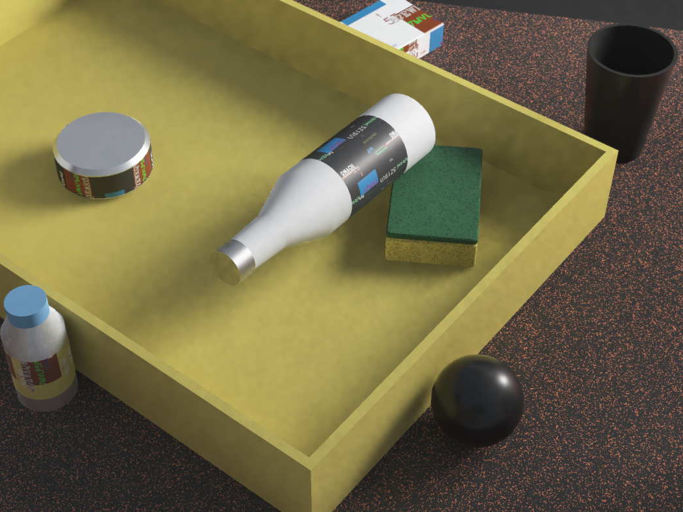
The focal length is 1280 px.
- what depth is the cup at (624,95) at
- 108.4 centimeters
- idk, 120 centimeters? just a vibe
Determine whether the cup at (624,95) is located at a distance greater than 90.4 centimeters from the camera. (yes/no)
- yes
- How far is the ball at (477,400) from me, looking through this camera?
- 88.9 centimeters
